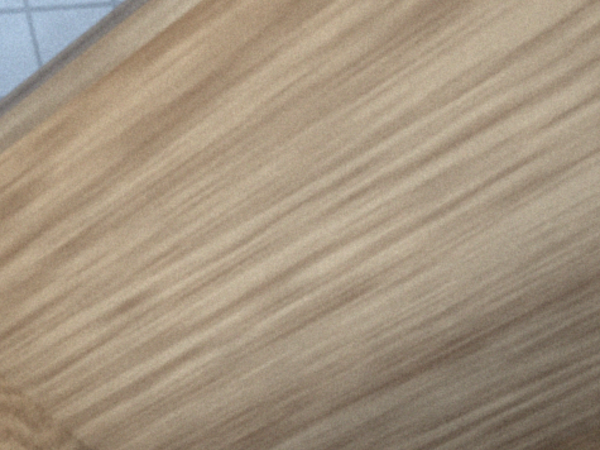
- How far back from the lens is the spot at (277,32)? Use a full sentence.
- The distance from the camera to the spot at (277,32) is 15.1 centimetres.
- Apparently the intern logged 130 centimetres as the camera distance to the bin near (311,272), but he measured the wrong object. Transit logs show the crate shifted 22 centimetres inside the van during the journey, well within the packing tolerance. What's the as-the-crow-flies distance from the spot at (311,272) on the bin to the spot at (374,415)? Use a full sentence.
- Taking depth into account, the spot at (311,272) on the bin and the spot at (374,415) are 6 centimetres apart.
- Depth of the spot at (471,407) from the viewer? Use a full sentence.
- Measured from the camera, the spot at (471,407) is 21.2 centimetres away.
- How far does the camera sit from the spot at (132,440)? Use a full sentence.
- The range from the camera to the spot at (132,440) is 20.8 centimetres.
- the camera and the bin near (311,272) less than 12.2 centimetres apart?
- no
